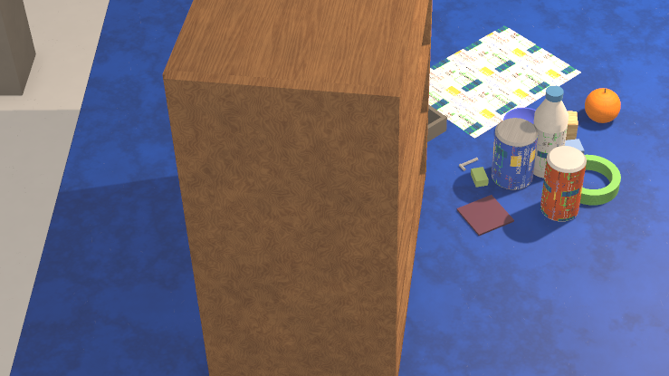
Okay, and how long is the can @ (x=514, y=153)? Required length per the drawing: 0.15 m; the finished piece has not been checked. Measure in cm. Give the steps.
Depth ≈ 206.1 cm
Opposite edges: (511, 189), (517, 117)
Size in pixels = √((517 − 511)² + (189 − 117)²) = 72 px
Focal length ≈ 1180 px
Actual size = depth × size in pixels / focal length = 206.1 × 72 / 1180 = 12.6 cm
